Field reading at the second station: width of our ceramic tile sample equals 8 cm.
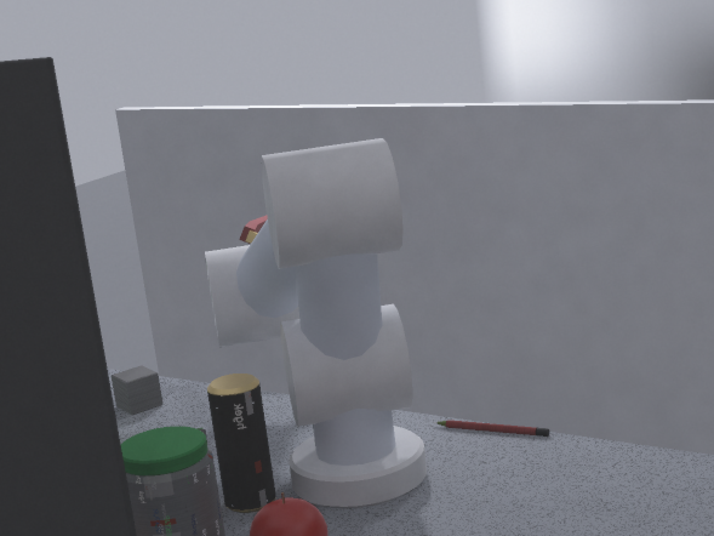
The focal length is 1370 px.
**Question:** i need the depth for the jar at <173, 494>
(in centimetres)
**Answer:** 121

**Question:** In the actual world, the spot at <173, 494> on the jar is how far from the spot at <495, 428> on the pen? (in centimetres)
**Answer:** 43

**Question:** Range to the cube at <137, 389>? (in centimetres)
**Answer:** 169

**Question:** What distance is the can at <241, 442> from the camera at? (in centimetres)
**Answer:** 136

